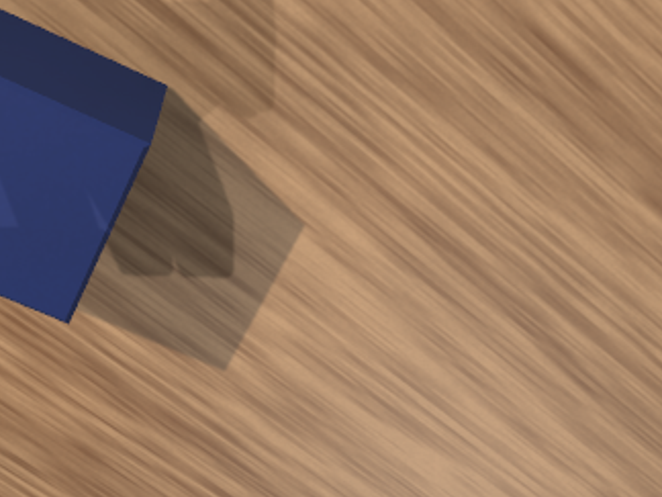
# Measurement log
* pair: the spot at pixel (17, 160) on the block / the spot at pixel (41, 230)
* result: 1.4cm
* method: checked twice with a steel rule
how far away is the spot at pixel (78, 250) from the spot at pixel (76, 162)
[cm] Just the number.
1.7
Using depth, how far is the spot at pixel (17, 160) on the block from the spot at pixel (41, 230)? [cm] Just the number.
1.4
